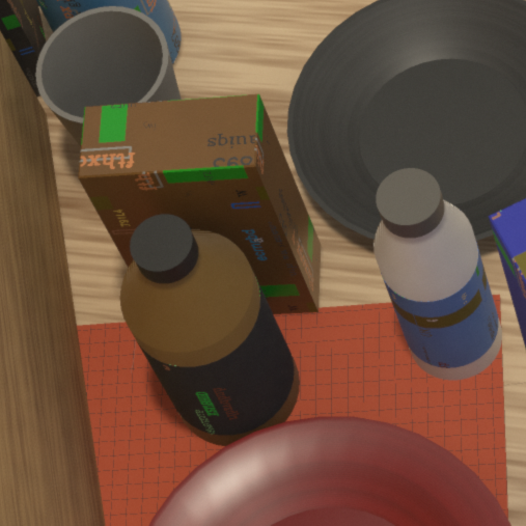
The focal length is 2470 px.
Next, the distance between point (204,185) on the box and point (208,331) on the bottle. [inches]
Approximately 2.8 inches
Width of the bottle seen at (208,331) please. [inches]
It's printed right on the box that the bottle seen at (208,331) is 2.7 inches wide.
2.7 inches
